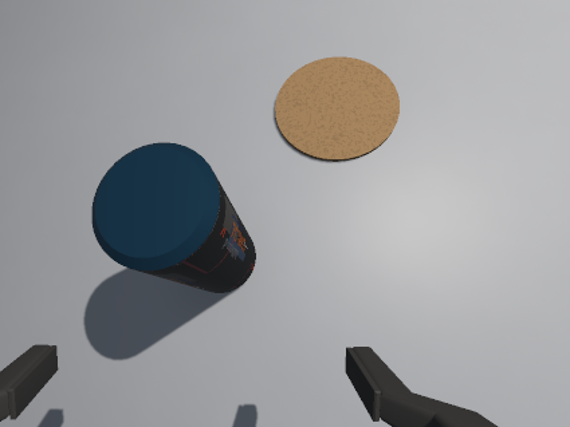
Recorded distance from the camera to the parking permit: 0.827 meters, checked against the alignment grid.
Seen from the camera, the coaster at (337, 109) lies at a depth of 0.277 meters.
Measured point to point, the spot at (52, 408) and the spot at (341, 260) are 0.233 meters apart.
